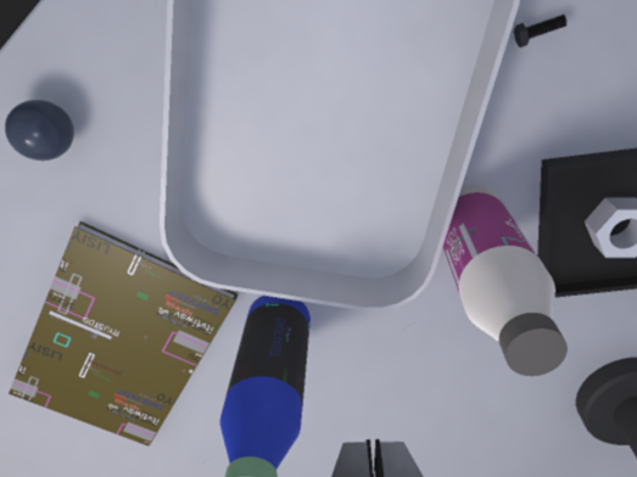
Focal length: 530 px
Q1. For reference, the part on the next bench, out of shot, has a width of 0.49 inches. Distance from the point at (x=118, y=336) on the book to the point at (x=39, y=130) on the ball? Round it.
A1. Approximately 7 inches.

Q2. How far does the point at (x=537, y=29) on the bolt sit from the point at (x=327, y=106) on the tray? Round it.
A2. Approximately 6 inches.

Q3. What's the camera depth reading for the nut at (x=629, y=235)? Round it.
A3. Approximately 15 inches.

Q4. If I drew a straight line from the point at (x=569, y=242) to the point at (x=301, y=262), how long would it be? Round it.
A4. Approximately 8 inches.

